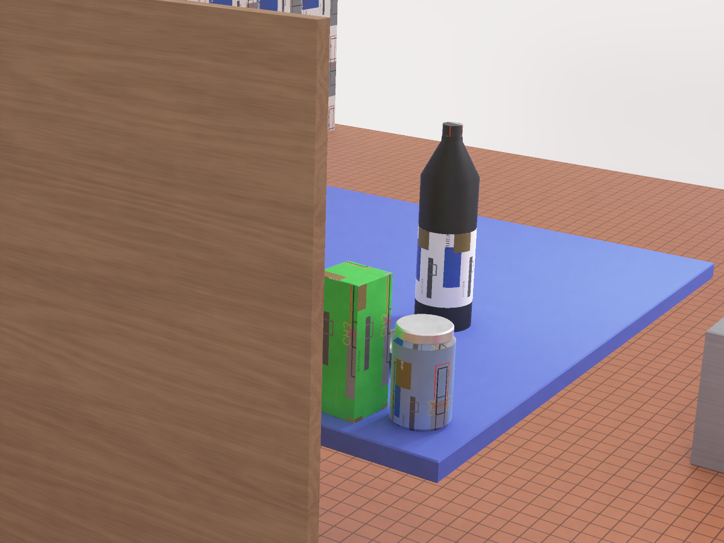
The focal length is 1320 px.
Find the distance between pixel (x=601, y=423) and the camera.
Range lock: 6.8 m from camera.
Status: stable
6.8 m.
